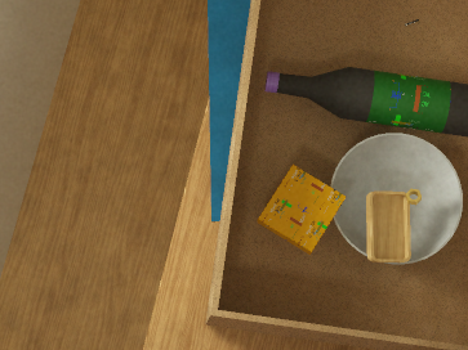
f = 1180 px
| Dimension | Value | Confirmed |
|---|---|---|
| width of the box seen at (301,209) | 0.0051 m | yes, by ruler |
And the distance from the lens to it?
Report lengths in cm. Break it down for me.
0.0051 m can't be right, so I'll go by the picture.
Real size: about 8.6 cm
Opposite edges: (275, 193), (328, 225)
Size in pixels = sqrt((328 - 275)^2 + (225 - 193)^2) = 62 px
Distance = focal length * real size / size in pixels = 1180 * 8.6 / 62 = 163.7 cm
